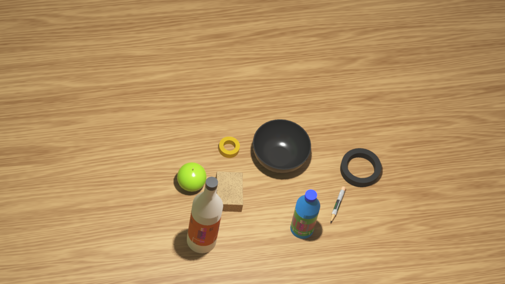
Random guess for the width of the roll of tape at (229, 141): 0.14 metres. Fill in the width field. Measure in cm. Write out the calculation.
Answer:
Distance ~ 493.8 cm
Opposite edges: (218, 147), (239, 147)
Apparent size = 239 - 218 = 21 px
Focal length ~ 1880 px
Actual size = distance * apparent size / focal length = 493.8 * 21 / 1880 = 5.5 cm
